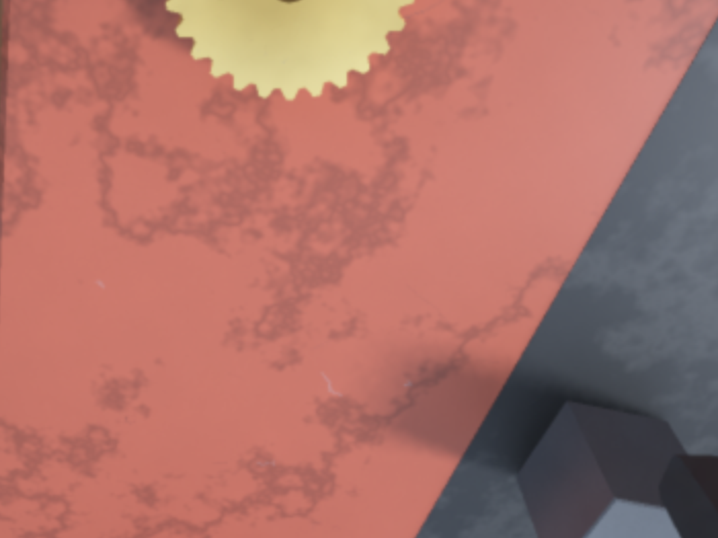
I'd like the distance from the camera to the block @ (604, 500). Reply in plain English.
Close to 19.9 centimetres.
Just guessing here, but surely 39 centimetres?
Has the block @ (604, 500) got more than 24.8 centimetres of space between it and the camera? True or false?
false
